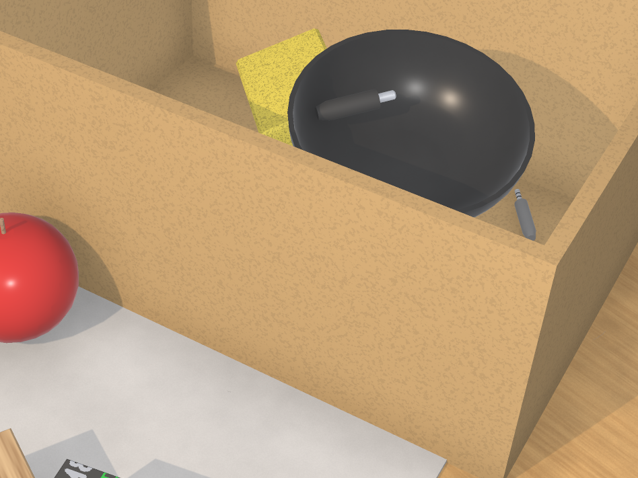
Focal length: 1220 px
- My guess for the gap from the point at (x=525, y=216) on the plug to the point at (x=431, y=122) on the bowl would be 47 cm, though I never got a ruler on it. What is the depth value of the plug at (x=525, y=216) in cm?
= 81.6
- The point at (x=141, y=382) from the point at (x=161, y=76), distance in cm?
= 29.8
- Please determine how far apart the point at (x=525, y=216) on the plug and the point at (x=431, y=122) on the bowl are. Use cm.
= 11.9
